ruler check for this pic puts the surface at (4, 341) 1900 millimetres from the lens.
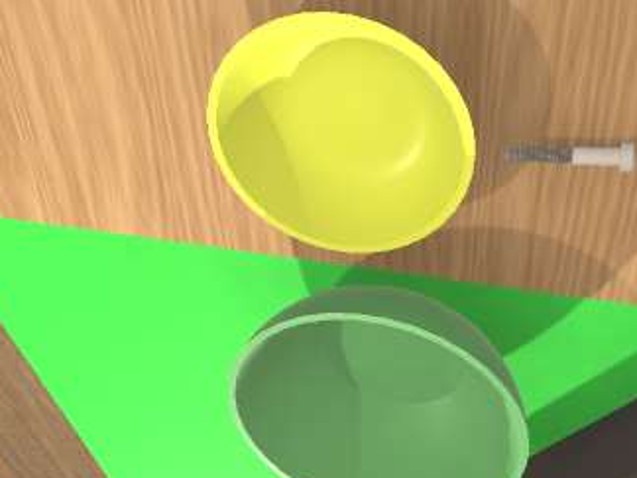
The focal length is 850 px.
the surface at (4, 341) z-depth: 1900 millimetres
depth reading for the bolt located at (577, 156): 268 millimetres
